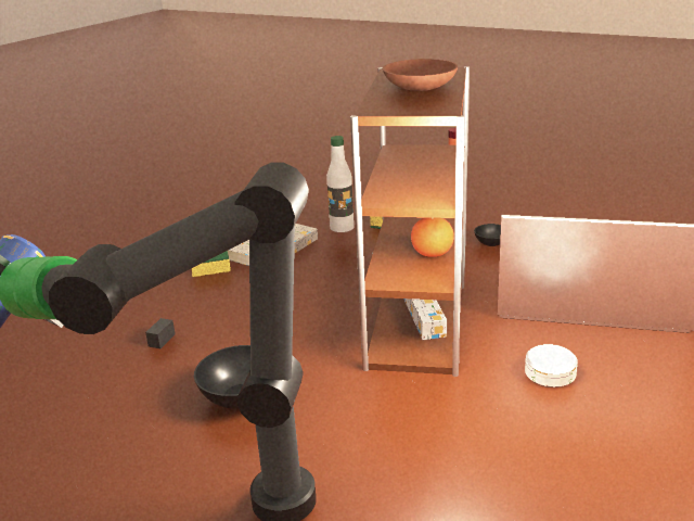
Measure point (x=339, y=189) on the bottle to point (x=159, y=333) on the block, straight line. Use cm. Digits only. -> 59.6
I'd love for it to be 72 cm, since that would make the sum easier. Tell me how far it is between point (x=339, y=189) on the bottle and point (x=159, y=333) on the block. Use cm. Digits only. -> 59.6
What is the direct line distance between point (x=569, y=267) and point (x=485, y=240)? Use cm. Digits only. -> 37
